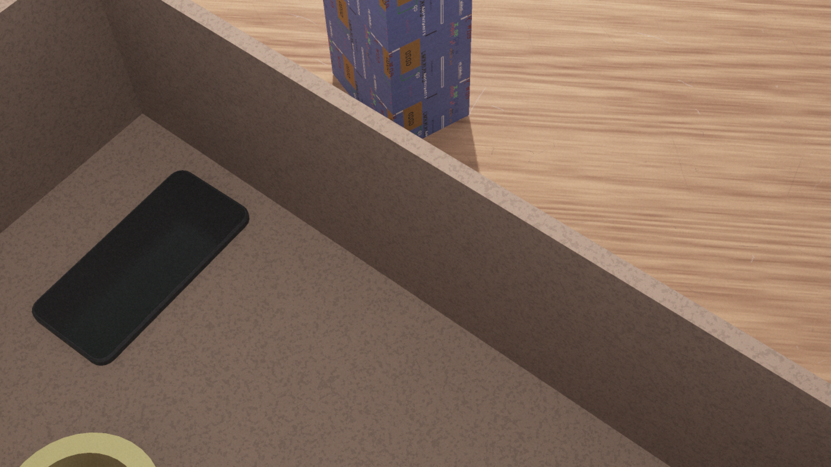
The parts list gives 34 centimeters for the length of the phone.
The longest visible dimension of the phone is 34 centimeters.
